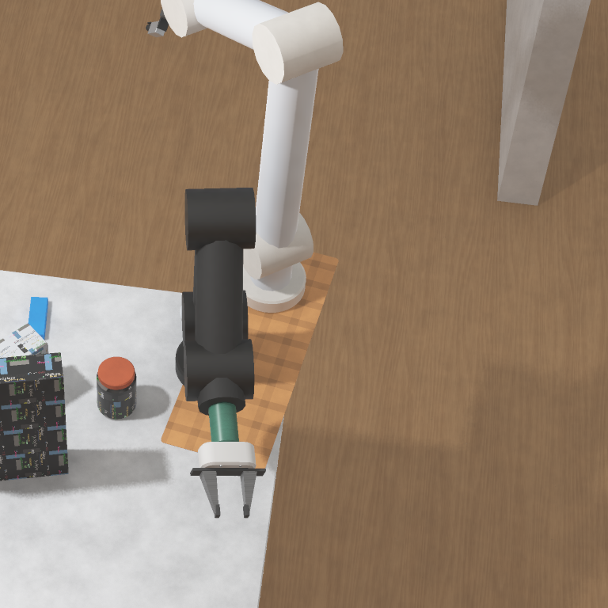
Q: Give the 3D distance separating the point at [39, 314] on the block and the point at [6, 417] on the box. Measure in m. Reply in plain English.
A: In the real scene, the point at [39, 314] on the block and the point at [6, 417] on the box are separated by 0.41 meters, point to point.
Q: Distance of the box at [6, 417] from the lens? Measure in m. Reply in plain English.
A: Measured from the camera, the box at [6, 417] is 3.15 meters away.
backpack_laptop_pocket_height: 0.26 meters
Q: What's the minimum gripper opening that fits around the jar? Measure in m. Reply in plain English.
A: The physical width of the jar comes out to 0.07 meters.
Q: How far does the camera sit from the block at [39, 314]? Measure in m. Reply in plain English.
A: Along the camera's viewing axis, the block at [39, 314] is 3.52 meters out.
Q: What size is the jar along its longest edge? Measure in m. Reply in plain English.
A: Along its longest axis, the jar measures 0.12 meters.
